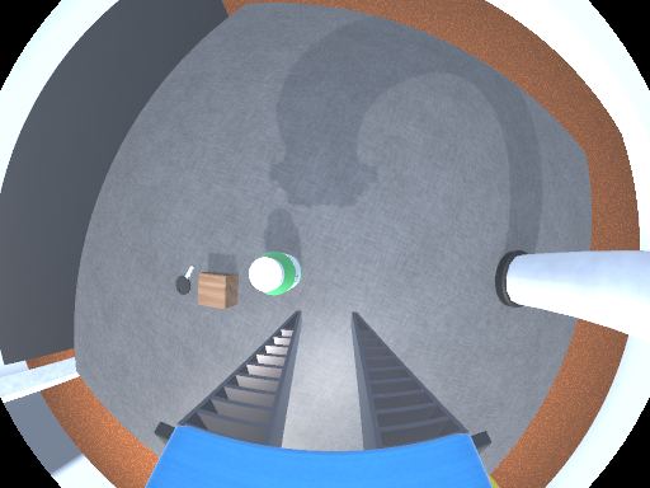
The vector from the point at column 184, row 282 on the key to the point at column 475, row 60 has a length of 0.74 m.
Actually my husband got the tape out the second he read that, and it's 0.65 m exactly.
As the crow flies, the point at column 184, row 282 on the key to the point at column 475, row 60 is 0.65 m.
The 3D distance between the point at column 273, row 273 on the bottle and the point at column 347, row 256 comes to 0.1 m.
